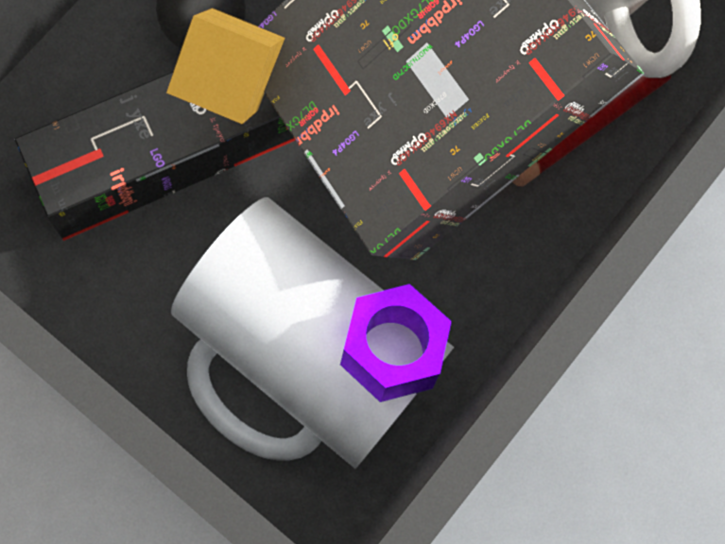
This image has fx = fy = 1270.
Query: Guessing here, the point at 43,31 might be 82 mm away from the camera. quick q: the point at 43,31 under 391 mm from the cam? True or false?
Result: False
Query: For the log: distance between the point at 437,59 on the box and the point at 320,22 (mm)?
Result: 55 mm
